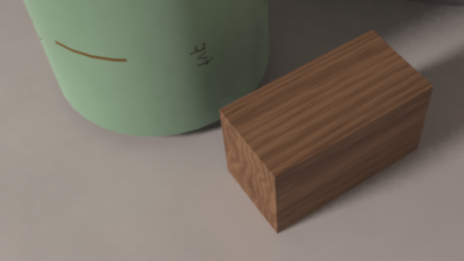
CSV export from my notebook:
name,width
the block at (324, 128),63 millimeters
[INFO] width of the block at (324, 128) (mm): 63
